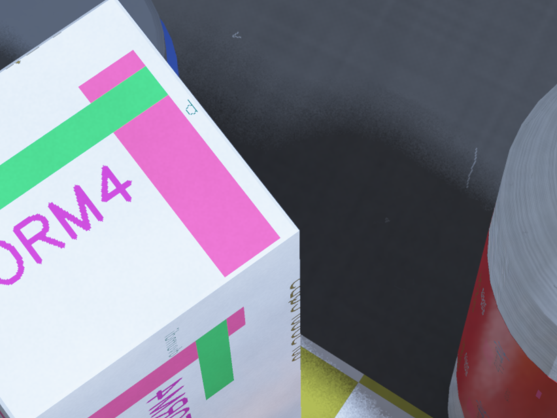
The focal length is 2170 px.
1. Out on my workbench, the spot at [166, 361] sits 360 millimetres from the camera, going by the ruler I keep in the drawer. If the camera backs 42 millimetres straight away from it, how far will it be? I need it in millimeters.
402 millimetres
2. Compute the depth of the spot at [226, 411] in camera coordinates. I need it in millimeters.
~417 millimetres
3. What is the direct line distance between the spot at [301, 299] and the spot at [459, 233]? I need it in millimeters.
~40 millimetres
